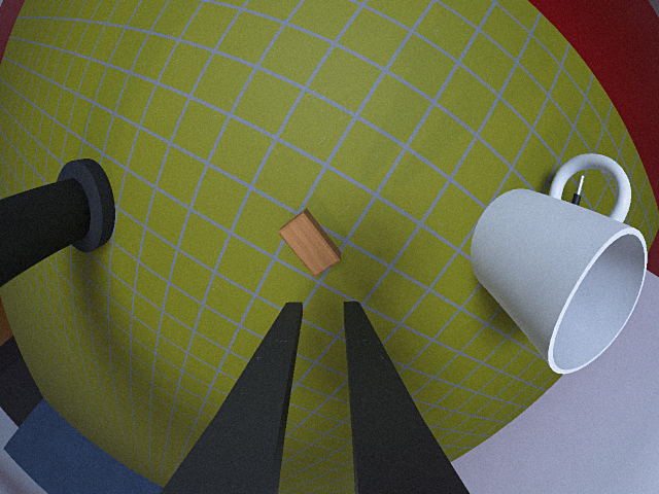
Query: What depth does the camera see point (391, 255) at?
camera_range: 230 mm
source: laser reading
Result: The distance between the lens and point (391, 255) is 230 mm.
